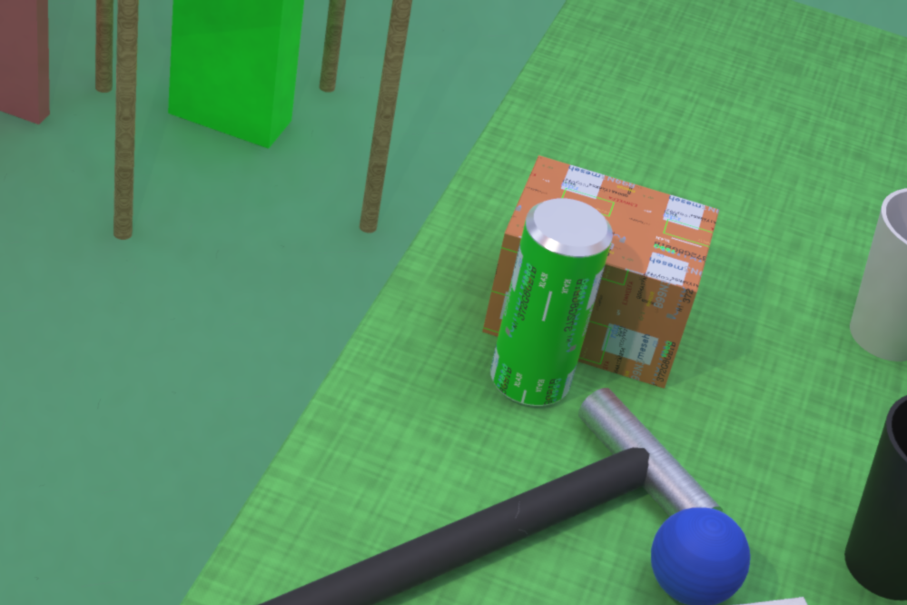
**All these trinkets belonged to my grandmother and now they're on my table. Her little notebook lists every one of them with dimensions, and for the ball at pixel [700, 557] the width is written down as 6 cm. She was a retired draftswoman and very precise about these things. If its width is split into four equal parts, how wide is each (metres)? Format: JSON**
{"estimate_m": 0.015}

